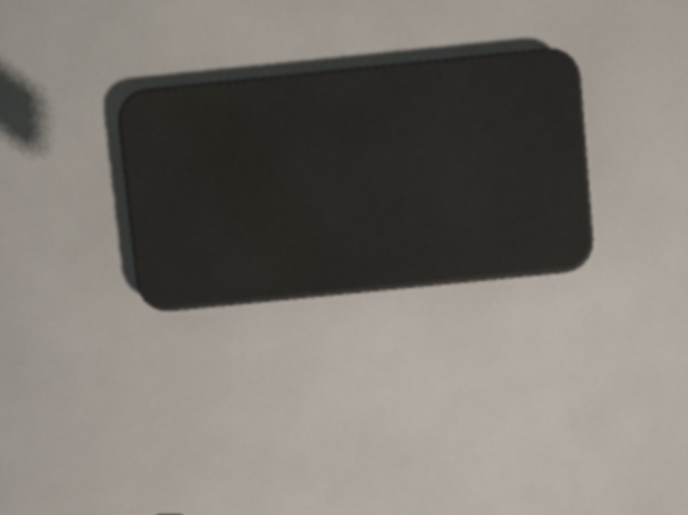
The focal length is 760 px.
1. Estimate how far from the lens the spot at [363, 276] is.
about 10.3 in
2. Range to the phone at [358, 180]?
about 10.3 in
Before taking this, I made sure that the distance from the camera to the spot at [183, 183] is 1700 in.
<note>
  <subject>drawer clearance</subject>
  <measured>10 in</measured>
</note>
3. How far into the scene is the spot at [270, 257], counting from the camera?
about 10.3 in
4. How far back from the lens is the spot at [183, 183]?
I think there's been a mix-up: it looks like 10.3 in, not 1700 in.
